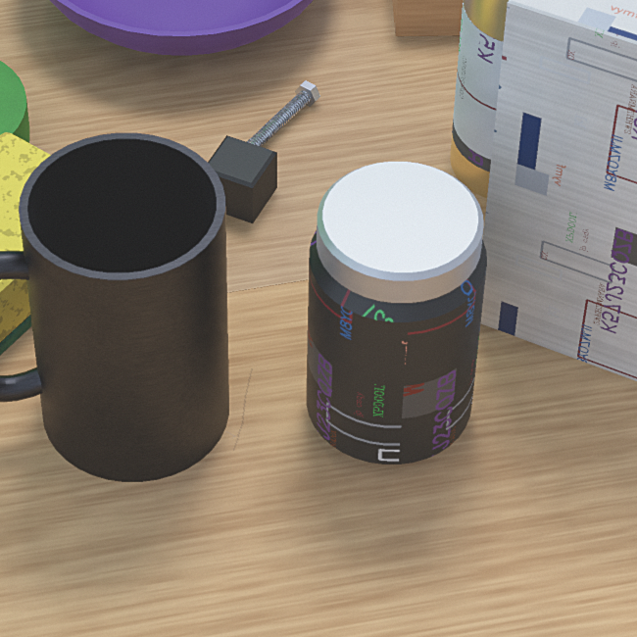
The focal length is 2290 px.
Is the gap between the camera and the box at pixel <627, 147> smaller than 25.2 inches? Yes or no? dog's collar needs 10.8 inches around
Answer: No.
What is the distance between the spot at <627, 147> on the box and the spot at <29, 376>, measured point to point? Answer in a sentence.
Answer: It's about 9 inches.
